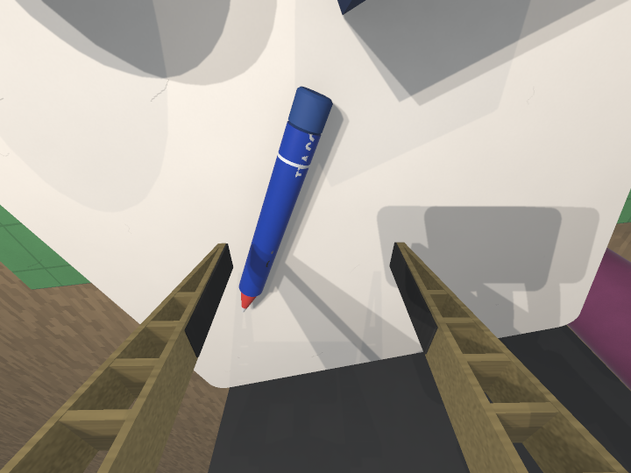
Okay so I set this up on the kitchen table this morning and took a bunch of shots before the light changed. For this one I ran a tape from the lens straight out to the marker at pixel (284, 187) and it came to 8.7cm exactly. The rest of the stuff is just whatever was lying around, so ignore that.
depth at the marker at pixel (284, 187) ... 8.7cm
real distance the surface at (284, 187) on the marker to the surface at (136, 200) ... 6.3cm
